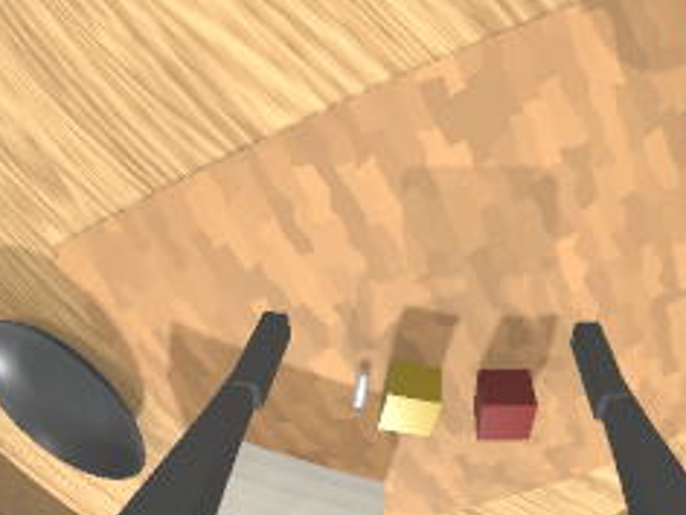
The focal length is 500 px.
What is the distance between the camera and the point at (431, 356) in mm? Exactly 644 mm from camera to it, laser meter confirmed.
644

